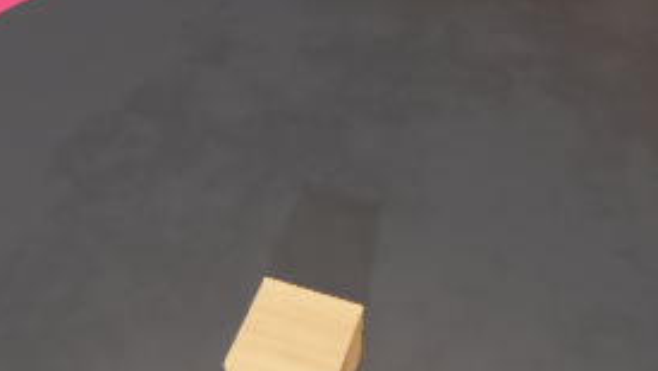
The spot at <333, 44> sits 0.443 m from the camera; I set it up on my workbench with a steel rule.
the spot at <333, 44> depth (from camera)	0.443 m
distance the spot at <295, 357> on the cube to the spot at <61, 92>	0.26 m
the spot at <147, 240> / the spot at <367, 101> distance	0.153 m
